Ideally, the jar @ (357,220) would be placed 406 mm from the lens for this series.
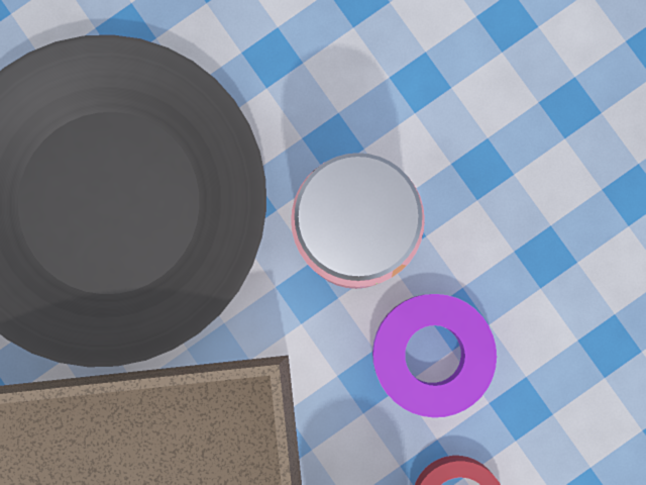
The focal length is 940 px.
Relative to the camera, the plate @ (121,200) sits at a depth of 525 mm.
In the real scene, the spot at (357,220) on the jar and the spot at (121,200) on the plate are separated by 171 mm, point to point.
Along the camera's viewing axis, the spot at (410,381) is 500 mm out.
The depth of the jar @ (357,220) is 413 mm.
